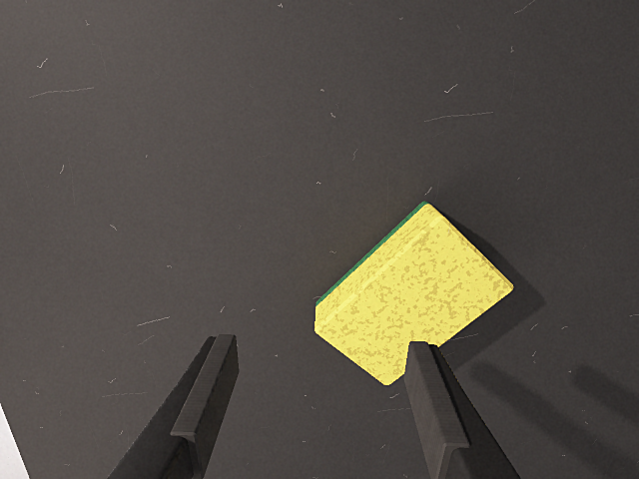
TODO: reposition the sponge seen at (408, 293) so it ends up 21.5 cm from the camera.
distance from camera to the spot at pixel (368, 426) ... 29.3 cm
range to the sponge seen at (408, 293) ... 20.4 cm
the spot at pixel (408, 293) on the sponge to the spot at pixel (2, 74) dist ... 27 cm
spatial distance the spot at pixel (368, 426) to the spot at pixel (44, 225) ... 29.4 cm
